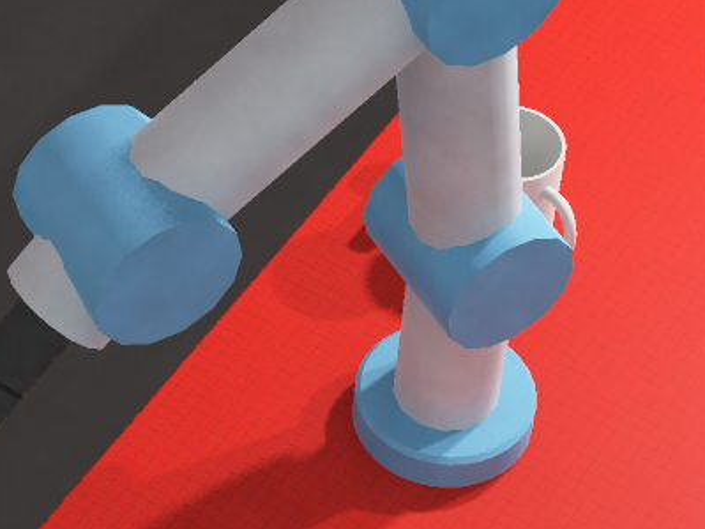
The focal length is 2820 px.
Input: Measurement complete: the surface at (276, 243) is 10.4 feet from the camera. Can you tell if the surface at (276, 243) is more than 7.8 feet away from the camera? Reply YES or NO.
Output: YES
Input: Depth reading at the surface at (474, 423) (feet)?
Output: The camera is 6.8 feet from the surface at (474, 423).
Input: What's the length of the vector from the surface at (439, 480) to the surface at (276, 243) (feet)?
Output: 3.7 feet
